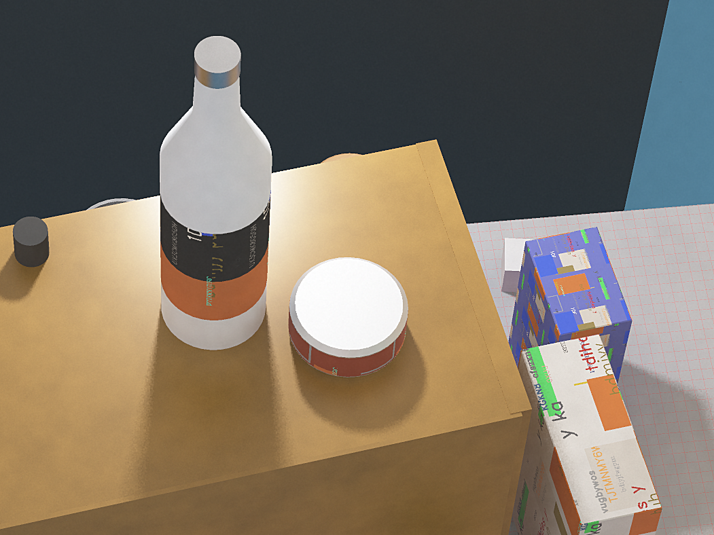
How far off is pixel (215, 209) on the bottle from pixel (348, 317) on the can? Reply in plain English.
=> The segment joining pixel (348, 317) on the can and pixel (215, 209) on the bottle has a length of 0.17 m.
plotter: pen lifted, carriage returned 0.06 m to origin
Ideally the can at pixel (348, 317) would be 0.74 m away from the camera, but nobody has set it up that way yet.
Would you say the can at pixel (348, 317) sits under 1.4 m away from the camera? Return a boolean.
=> false
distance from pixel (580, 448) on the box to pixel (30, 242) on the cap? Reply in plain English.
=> The distance from pixel (580, 448) on the box to pixel (30, 242) on the cap is 0.45 m.
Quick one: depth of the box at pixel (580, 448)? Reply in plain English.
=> The range from the camera to the box at pixel (580, 448) is 2.31 m.
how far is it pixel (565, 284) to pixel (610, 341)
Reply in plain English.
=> The distance from pixel (565, 284) to pixel (610, 341) is 0.06 m.
